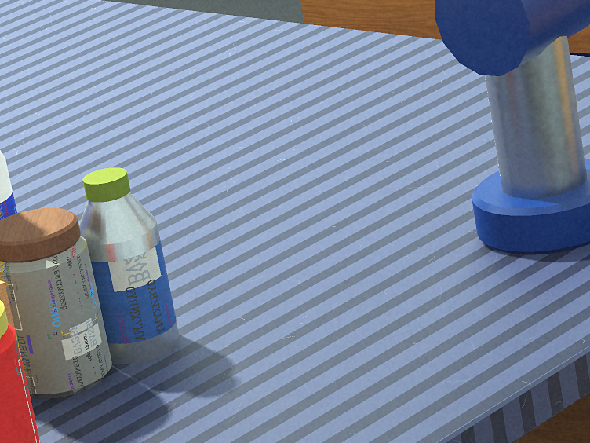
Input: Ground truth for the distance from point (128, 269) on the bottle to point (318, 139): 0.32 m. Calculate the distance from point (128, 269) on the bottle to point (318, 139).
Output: I get 0.32 m.
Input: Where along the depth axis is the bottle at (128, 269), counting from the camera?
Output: The depth is 1.38 m.
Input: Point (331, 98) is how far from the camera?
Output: The camera is 1.75 m from point (331, 98).
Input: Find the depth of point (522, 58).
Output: 1.4 m.
